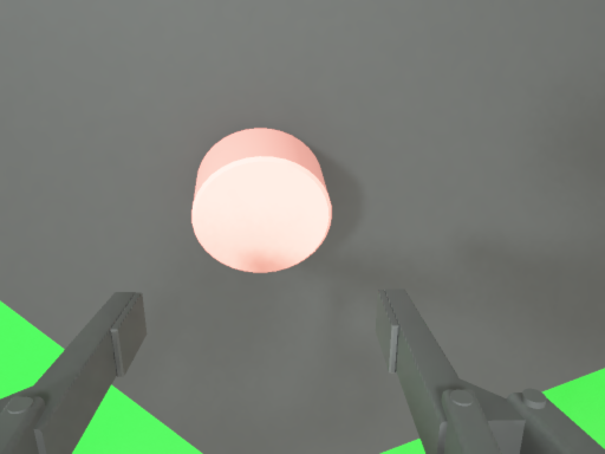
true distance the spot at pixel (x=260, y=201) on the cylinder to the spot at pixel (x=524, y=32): 13.2 cm
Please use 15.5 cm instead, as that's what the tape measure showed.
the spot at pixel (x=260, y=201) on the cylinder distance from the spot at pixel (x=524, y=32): 15.5 cm
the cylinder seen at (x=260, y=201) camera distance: 23.6 cm
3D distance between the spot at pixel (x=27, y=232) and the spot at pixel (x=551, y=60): 29.9 cm
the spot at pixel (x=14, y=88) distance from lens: 22.7 cm
